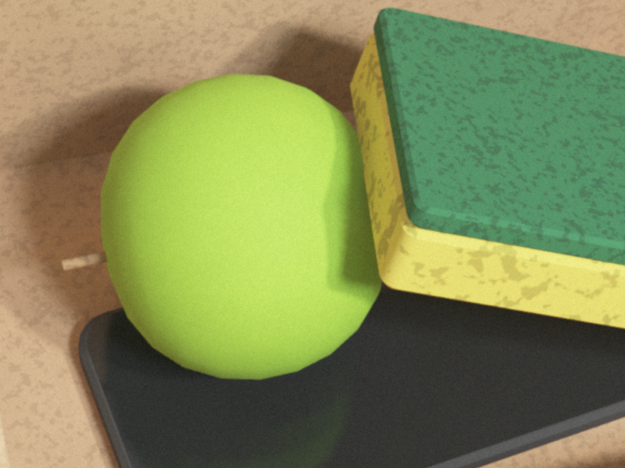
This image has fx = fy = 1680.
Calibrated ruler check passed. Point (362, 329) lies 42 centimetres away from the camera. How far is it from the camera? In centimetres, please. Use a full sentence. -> Measured from the camera, point (362, 329) is 42 centimetres away.
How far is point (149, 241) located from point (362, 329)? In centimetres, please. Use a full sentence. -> Going straight from point (149, 241) to point (362, 329) covers 7.8 centimetres.
